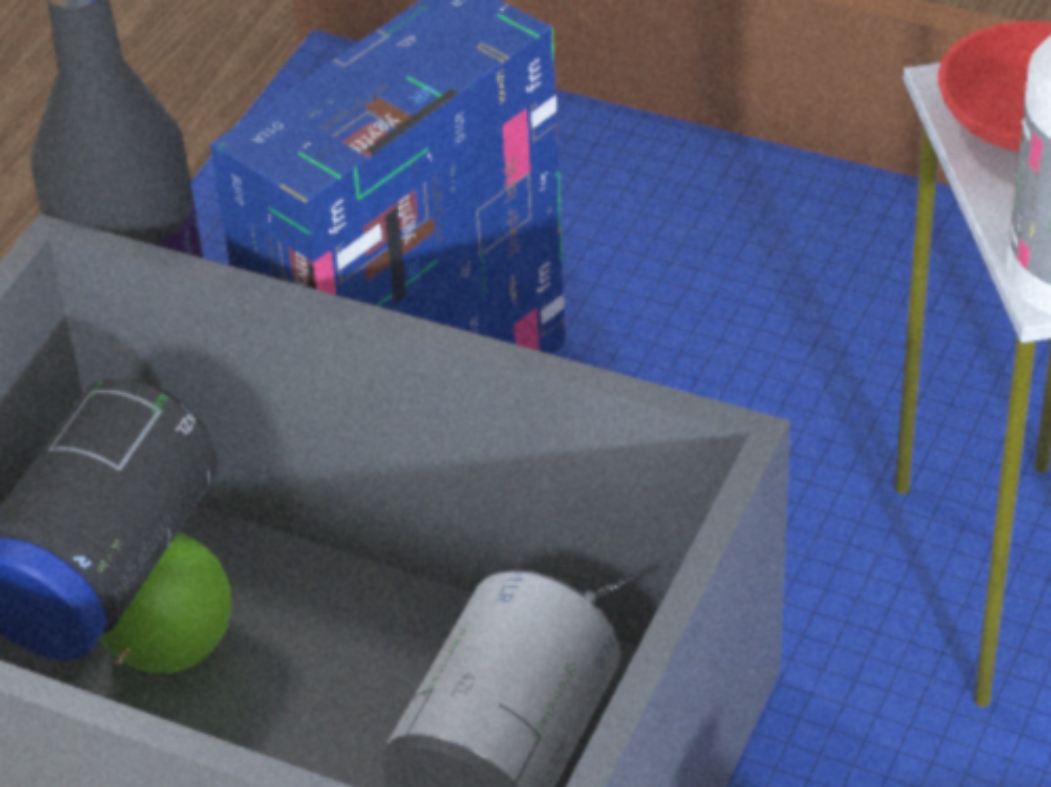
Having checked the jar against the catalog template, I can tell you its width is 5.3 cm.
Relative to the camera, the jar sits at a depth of 90.1 cm.
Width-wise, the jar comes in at 5.3 cm.
